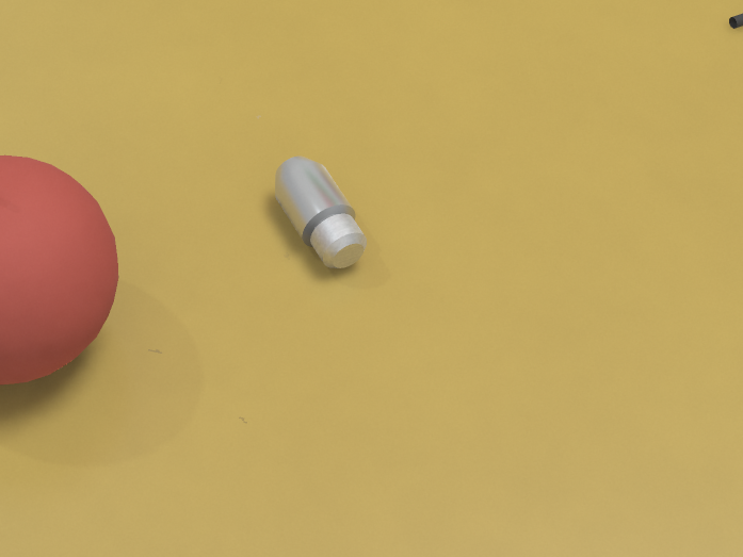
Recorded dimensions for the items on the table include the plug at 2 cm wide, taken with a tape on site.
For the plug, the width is 2 cm.
